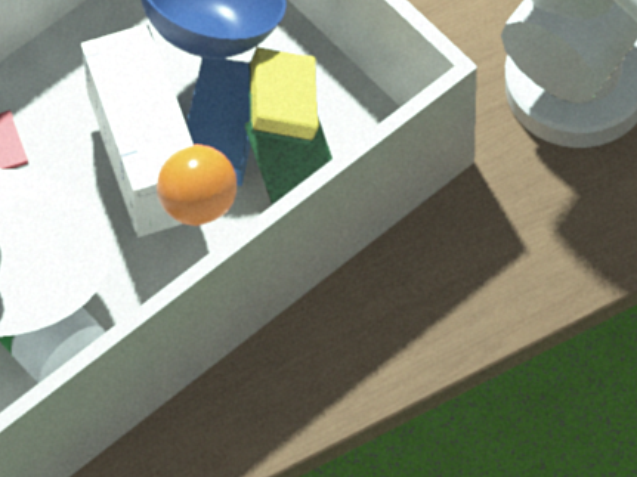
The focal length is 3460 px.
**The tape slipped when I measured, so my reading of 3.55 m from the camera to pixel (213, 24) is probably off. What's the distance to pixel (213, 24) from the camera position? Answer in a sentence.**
In camera coordinates, pixel (213, 24) has a depth of 3.25 m.

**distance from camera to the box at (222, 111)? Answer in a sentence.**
The depth of the box at (222, 111) is 3.28 m.

